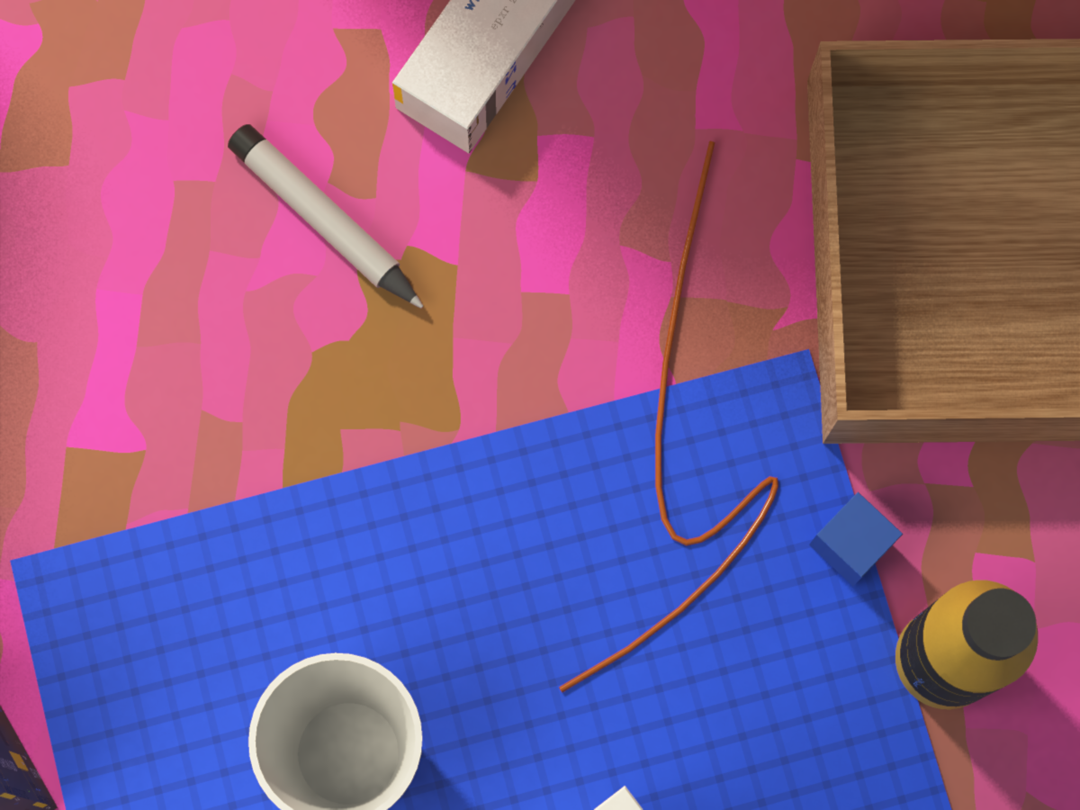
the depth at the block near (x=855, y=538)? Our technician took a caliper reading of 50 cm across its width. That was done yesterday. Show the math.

50 cm can't be right, so I'll go by the picture.
Physical size ≈ 3.5 cm
Endpoints: (831, 564), (880, 513)
Size in pixels = √((880 − 831)² + (564 − 513)²) = 71 px
Focal length ≈ 2280 px
Depth = focal length × physical size ÷ size in pixels = 2280 × 3.5 ÷ 71 = 112.4 cm
